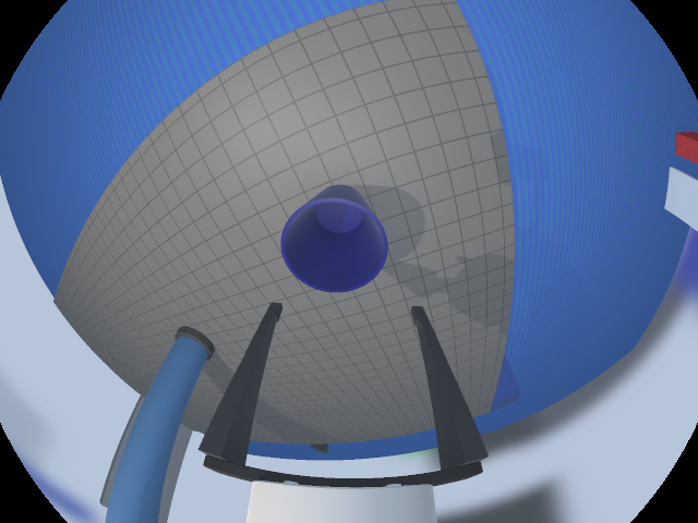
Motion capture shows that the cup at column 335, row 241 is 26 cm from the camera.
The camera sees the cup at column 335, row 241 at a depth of 26 cm.
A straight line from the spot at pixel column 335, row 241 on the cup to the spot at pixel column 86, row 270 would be 62.5 cm long.
